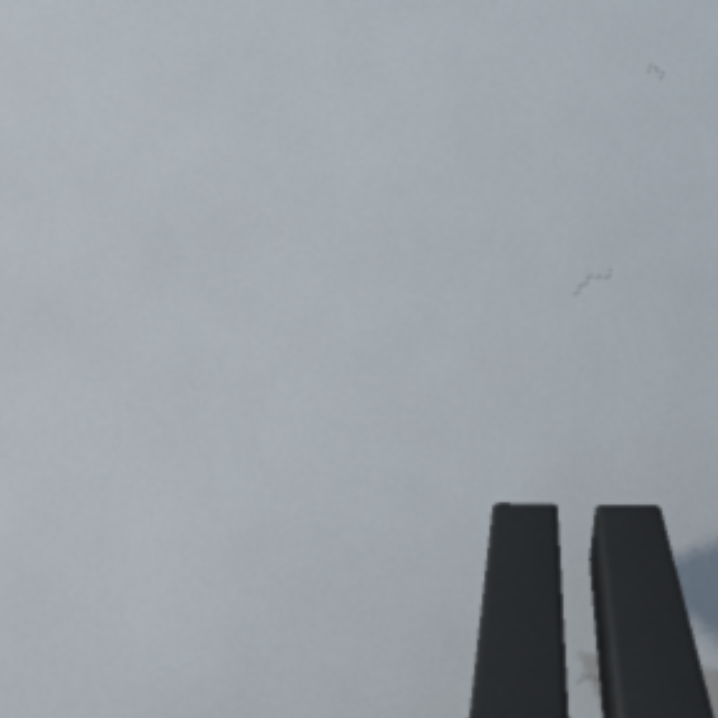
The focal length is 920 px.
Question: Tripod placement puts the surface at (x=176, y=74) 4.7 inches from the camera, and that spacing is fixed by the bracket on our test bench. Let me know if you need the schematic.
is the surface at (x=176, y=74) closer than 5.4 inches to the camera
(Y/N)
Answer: Y

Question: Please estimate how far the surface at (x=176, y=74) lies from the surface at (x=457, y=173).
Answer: The segment joining the surface at (x=176, y=74) and the surface at (x=457, y=173) has a length of 1.4 inches.

